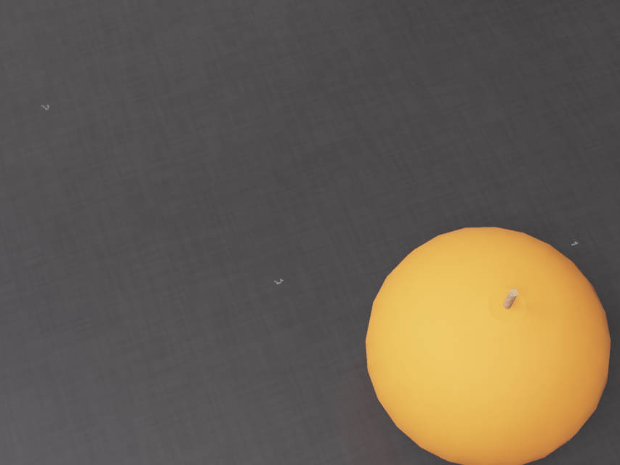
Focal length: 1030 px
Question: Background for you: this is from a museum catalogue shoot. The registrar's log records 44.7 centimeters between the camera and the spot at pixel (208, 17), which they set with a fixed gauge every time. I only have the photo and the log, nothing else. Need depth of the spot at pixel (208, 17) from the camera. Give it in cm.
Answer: Depth: 44.7cm.

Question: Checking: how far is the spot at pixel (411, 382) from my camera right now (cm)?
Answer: Depth: 31.8cm.

